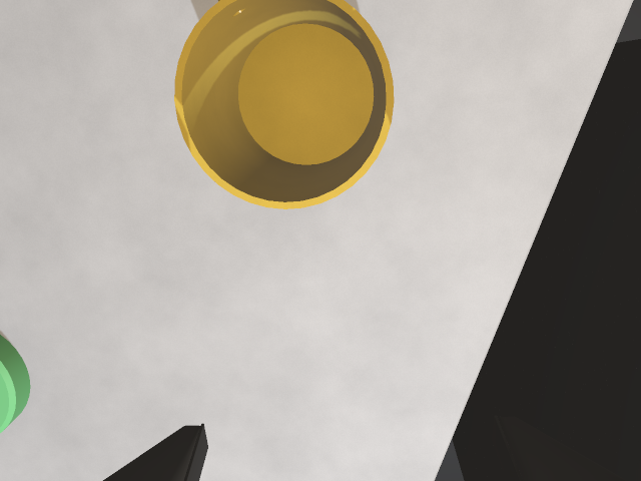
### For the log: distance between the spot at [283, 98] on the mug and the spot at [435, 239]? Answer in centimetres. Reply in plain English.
It comes to 12.9 cm.

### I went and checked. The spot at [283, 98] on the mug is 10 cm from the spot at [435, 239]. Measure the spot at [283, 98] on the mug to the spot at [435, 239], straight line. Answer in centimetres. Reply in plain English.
Straight line: 10 cm.

